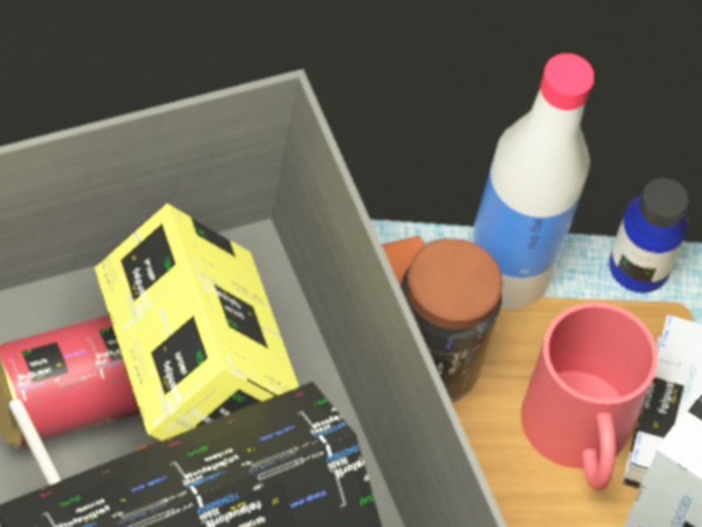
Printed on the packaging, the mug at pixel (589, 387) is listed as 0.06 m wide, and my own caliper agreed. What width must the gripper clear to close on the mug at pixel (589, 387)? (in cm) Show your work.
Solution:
Physical span = 6.0 cm, as given
So the width is 6.0 cm.
